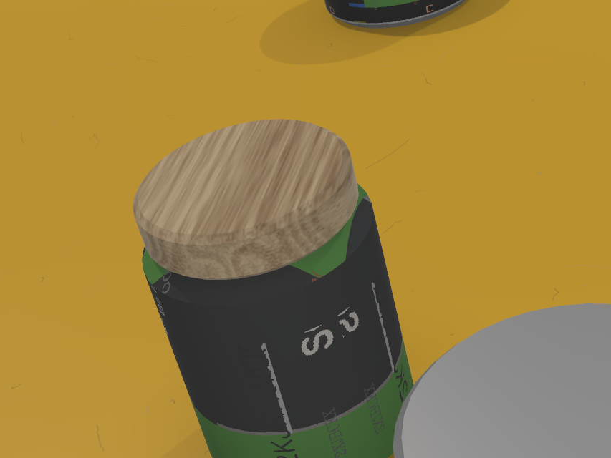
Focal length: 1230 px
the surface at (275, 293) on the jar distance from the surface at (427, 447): 107mm
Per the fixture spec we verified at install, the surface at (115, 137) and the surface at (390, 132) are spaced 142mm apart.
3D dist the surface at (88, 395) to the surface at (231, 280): 132mm
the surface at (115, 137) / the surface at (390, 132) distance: 142mm
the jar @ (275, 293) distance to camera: 325mm
